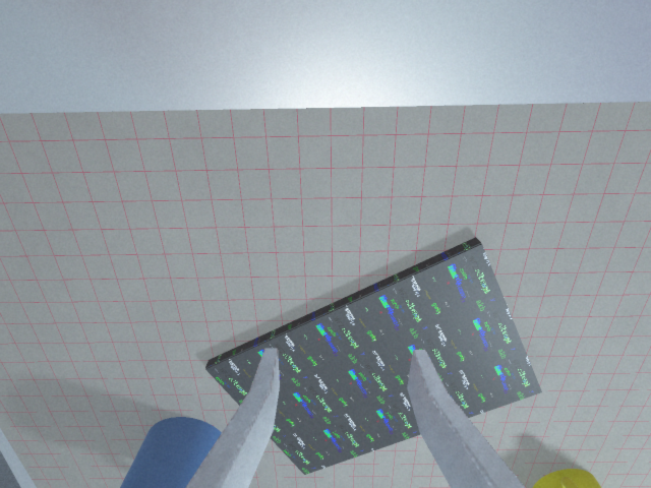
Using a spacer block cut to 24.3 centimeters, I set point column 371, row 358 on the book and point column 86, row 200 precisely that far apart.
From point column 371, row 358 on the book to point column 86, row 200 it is 24.3 centimeters.
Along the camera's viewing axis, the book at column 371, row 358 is 29 centimeters out.
